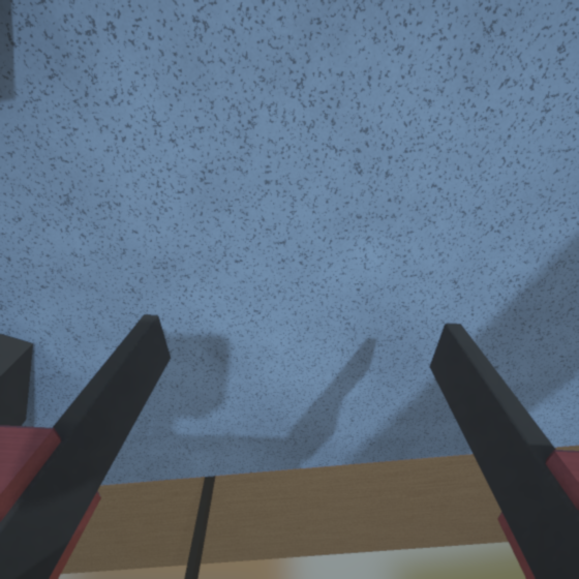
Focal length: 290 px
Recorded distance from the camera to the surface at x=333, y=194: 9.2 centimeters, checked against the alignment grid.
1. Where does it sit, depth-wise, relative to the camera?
It's 9.2 centimeters away.
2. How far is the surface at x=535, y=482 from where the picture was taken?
5.3 centimeters from the camera.
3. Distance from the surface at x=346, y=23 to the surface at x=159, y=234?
It comes to 7.9 centimeters.
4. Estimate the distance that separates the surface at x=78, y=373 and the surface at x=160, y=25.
Straight line: 14.1 centimeters.
